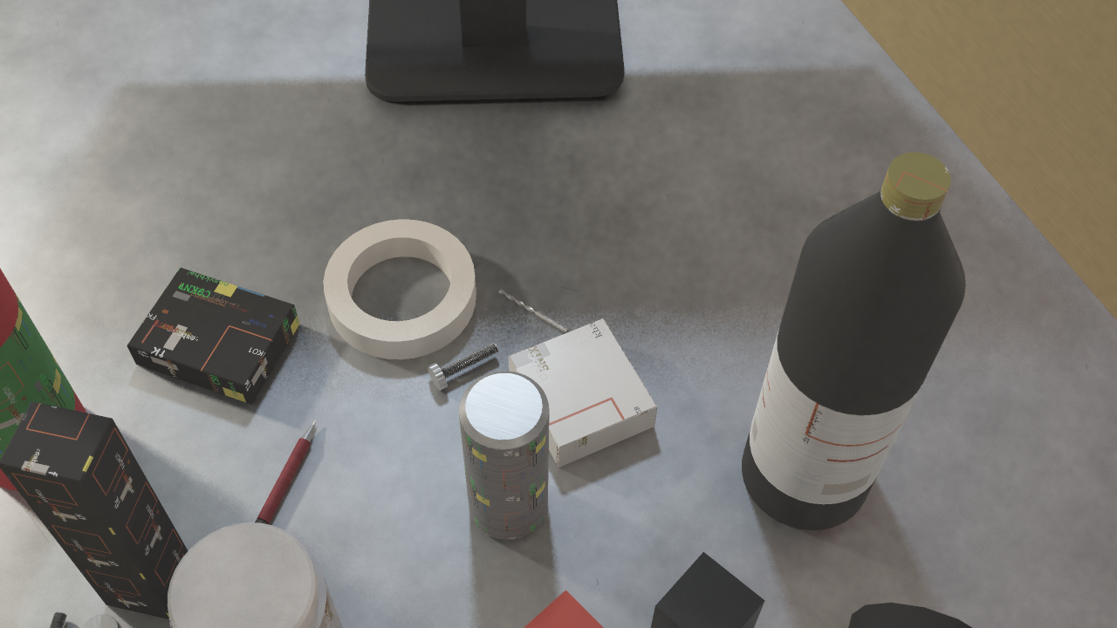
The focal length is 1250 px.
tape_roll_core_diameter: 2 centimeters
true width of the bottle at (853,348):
8 centimeters
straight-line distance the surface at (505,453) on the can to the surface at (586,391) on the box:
15 centimeters
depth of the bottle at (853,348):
66 centimeters
